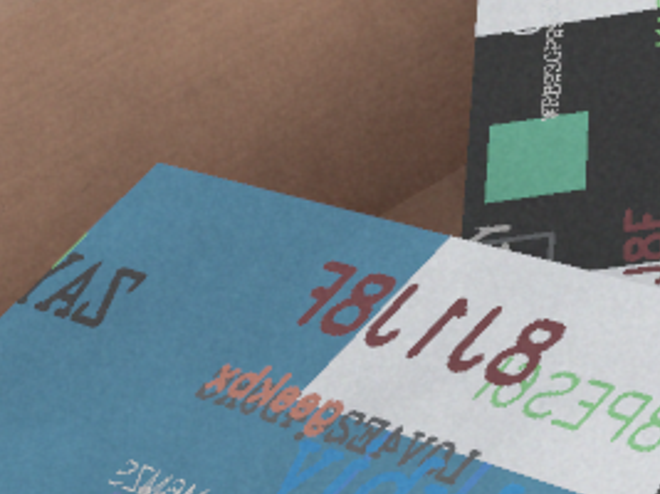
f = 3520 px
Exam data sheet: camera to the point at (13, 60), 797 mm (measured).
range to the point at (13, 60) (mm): 797
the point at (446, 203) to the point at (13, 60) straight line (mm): 159
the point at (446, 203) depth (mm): 916
